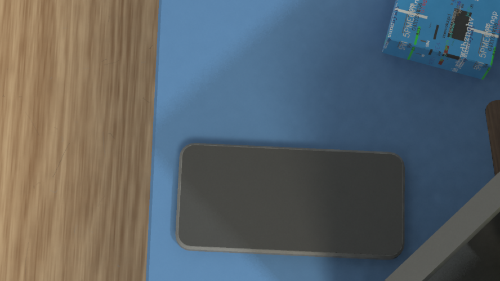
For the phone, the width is 7.5 centimetres.
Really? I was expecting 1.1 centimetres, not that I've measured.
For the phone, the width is 7.5 centimetres.
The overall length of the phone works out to 15.4 centimetres.
